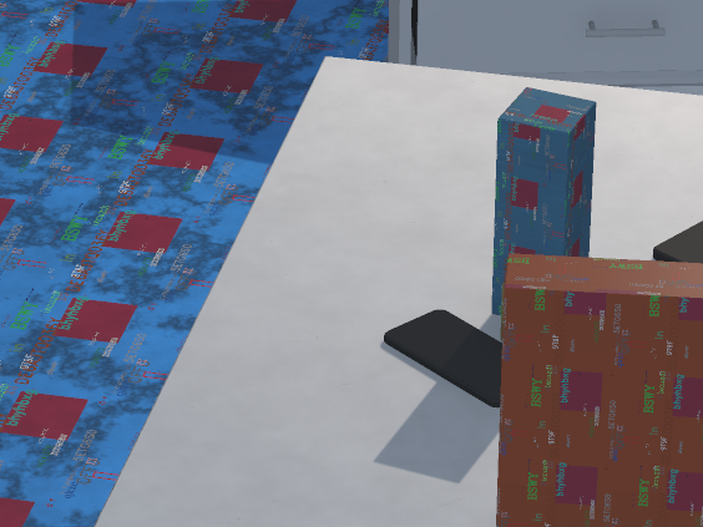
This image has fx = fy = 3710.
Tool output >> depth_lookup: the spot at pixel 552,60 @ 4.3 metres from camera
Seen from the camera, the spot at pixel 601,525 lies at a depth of 2.5 metres.
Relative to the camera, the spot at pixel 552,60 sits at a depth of 4.3 metres.
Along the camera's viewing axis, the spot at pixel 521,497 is 2.5 metres out.
